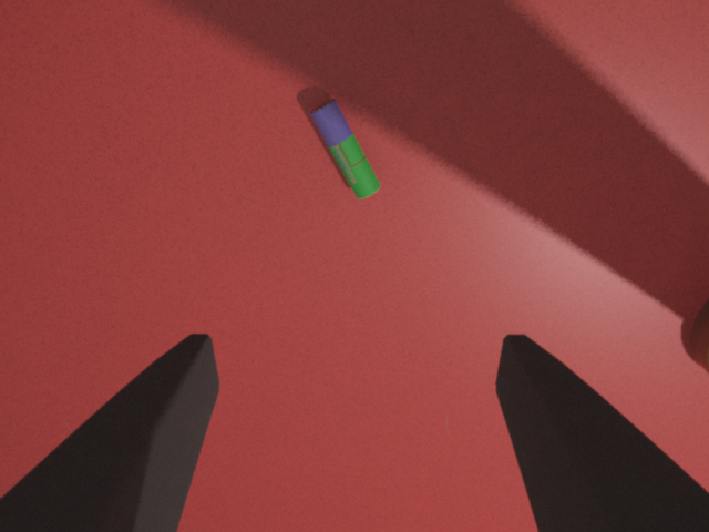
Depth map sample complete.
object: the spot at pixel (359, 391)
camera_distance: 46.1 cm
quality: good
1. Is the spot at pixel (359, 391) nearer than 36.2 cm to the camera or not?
no
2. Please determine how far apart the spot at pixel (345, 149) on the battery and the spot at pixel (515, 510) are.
44.7 cm
